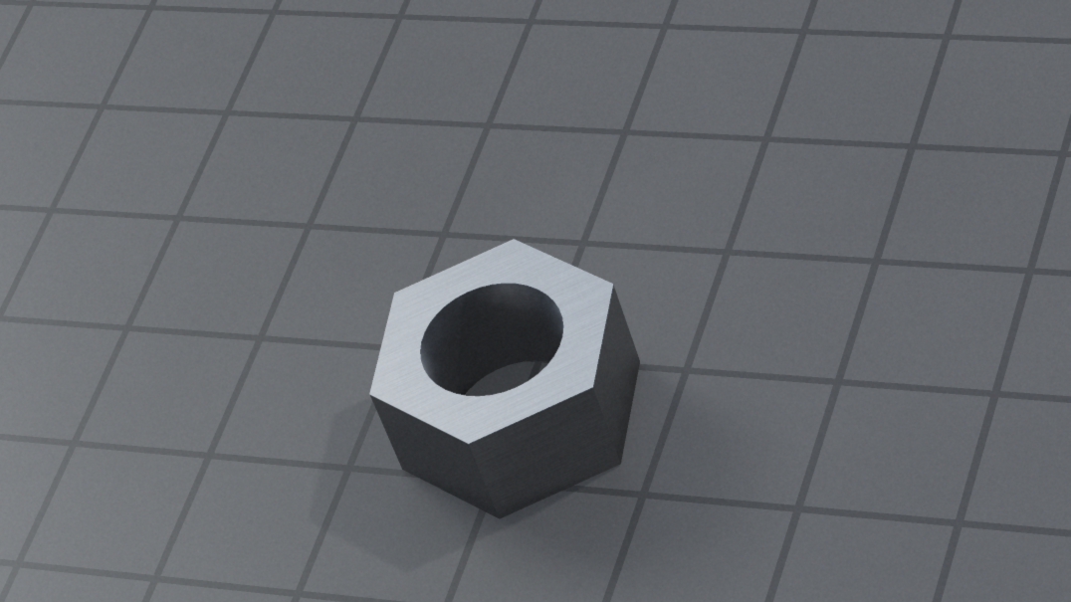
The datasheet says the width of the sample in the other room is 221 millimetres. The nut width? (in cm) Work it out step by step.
Distance ≈ 61.4 cm
Edges: (386, 433), (626, 324)
Size in pixels = √((626 − 386)² + (433 − 324)²) = 264 px
Focal length ≈ 3680 px
True size = distance × size in pixels / focal length = 61.4 × 264 / 3680 = 4.4 cm
